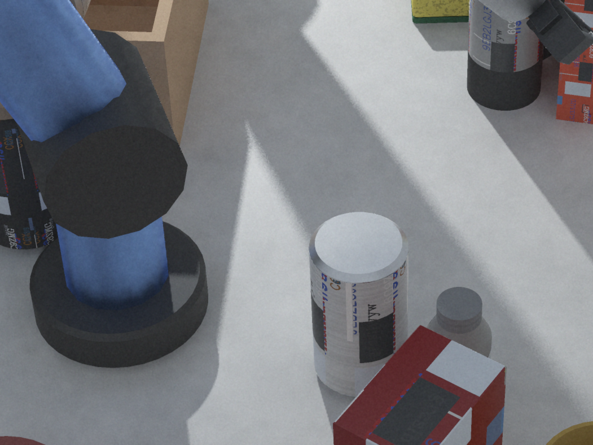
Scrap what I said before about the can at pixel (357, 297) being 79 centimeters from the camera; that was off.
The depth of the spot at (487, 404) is 115 centimeters.
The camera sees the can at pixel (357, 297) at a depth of 127 centimeters.
